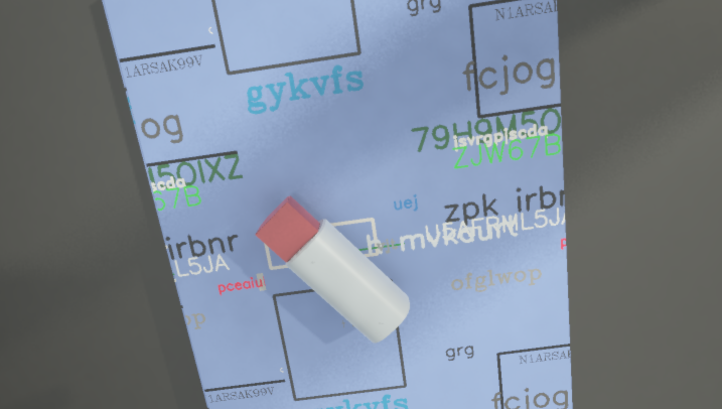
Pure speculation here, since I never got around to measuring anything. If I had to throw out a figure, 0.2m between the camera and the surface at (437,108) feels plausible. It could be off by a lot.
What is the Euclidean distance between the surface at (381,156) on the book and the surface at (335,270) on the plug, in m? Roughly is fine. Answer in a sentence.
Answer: The distance from the surface at (381,156) on the book to the surface at (335,270) on the plug is 0.04m.
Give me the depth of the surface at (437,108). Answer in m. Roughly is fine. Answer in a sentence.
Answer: The z-distance from the camera to the surface at (437,108) is 0.17m.
